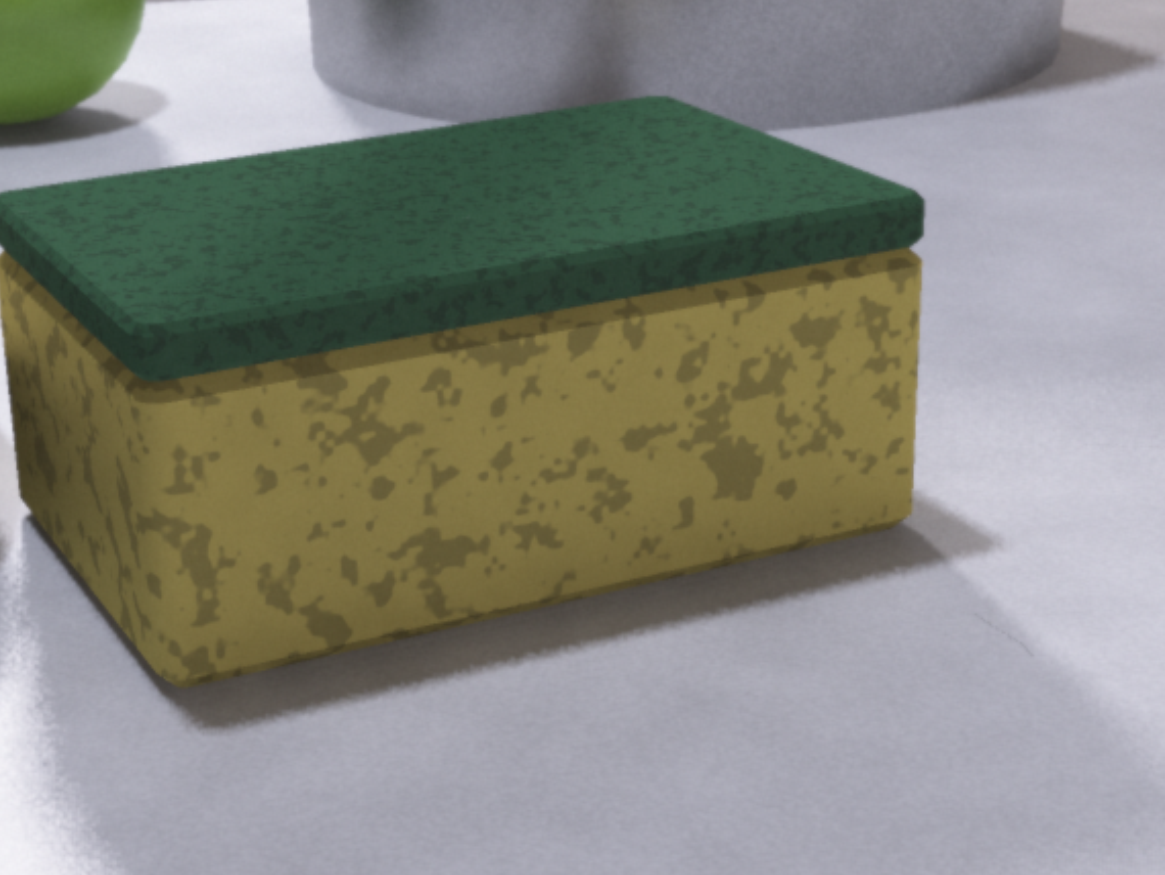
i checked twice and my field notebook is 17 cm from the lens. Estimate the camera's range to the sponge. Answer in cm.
24.8 cm or so.

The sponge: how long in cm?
Approximately 10.7 cm.

